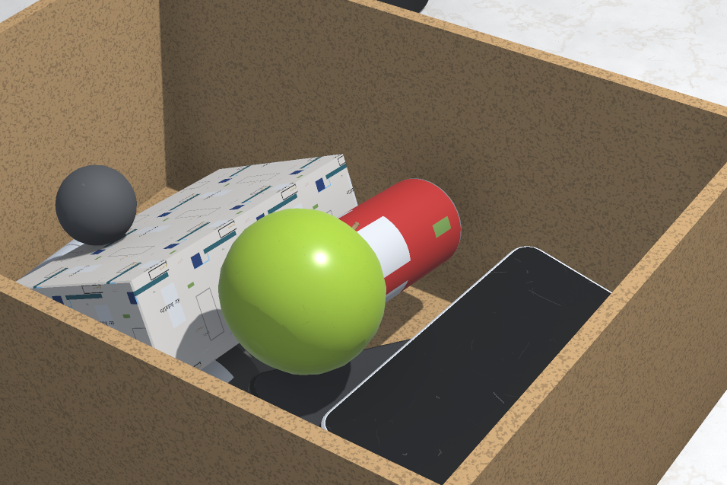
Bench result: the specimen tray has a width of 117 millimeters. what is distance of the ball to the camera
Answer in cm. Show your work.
Actual span ~ 4.2 cm
Opposite edges: (55, 205), (136, 205)
Apparent span = 136 - 55 = 81 px
Focal length ~ 1450 px
Depth = focal length * actual span / apparent span = 1450 * 4.2 / 81 = 75.2 cm
